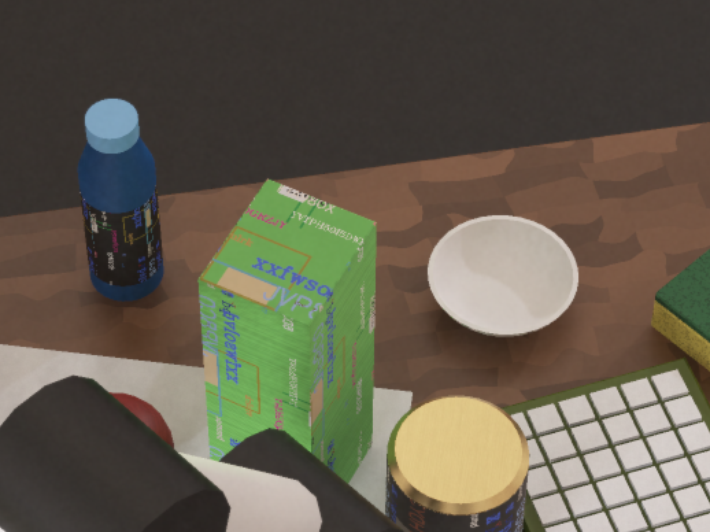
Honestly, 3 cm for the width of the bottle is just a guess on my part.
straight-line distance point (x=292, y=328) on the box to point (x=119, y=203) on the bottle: 22 cm
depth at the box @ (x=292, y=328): 130 cm
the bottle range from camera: 149 cm
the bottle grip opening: 4 cm
